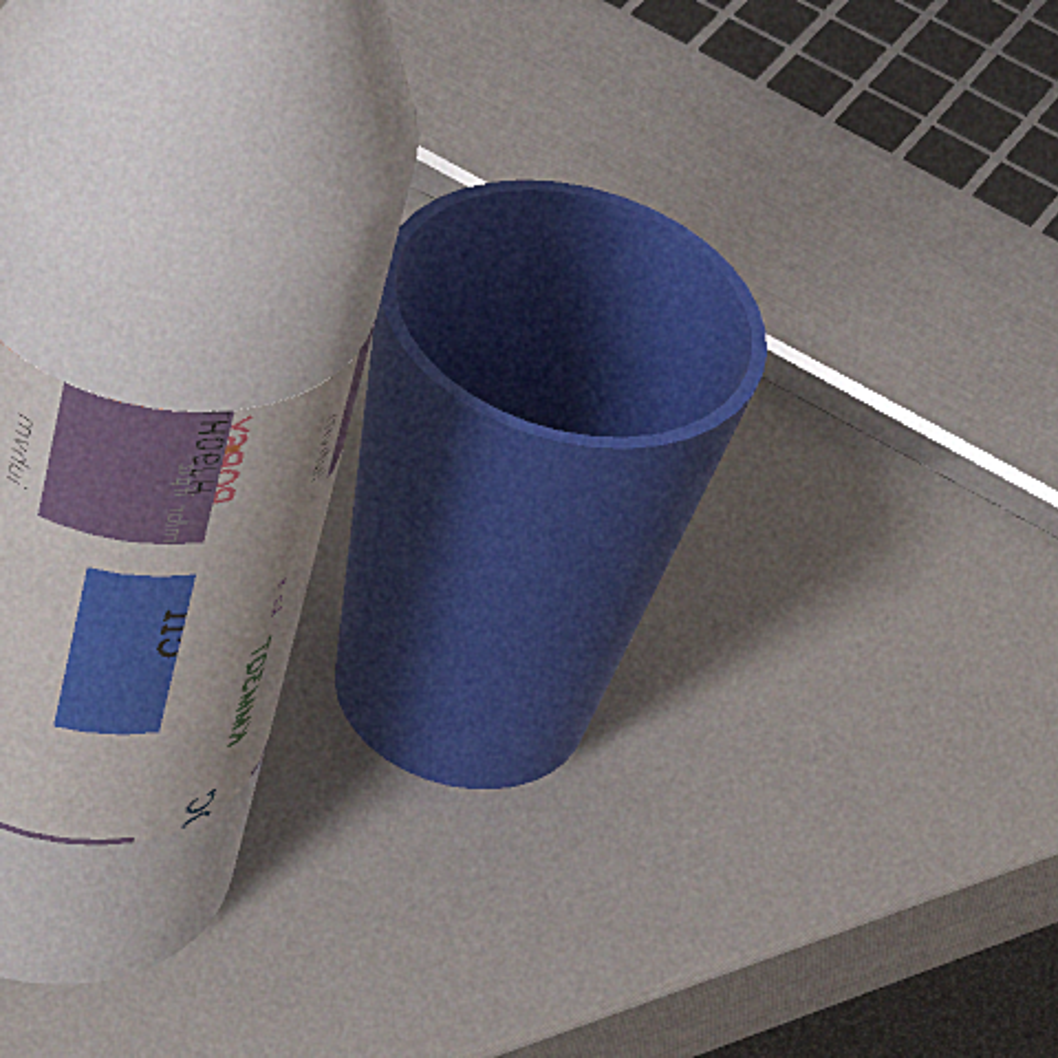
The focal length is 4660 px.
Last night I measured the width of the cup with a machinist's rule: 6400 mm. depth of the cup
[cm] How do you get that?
6400 mm can't be right, so I'll go by the picture.
Actual span ≈ 6.5 cm
Edges: (360, 446), (687, 528)
Span in the image = √((687 - 360)² + (528 - 446)²) = 337 px
Distance from the camera = focal length · actual span / span in the image = 4660 · 6.5 / 337 = 89.9 cm
